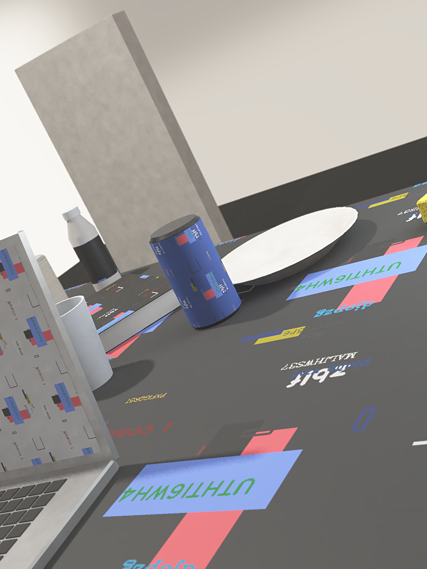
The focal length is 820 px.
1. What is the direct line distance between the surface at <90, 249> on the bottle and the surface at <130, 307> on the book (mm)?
309 millimeters
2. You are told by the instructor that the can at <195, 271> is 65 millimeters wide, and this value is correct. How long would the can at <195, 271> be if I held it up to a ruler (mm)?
132 millimeters
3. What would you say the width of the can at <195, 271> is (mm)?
65 millimeters
